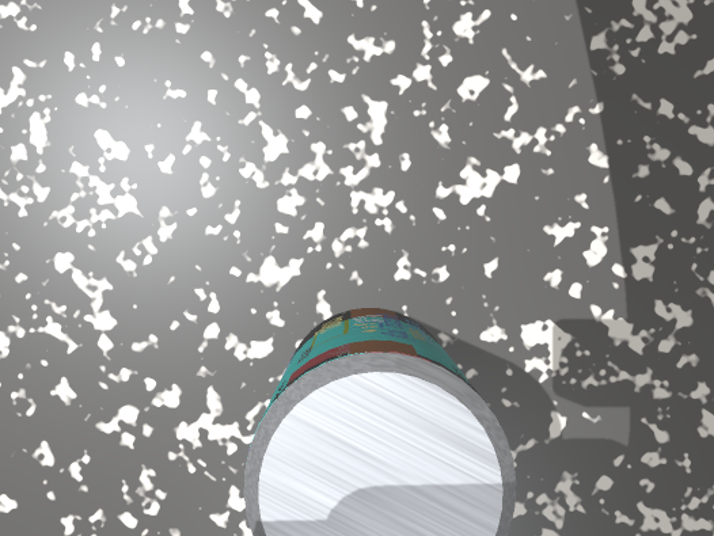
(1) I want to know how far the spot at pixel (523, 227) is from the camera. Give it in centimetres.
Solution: 30.6 centimetres
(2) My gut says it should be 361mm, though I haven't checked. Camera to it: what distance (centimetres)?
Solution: 30.6 centimetres
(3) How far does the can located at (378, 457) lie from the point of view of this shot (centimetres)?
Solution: 18.6 centimetres
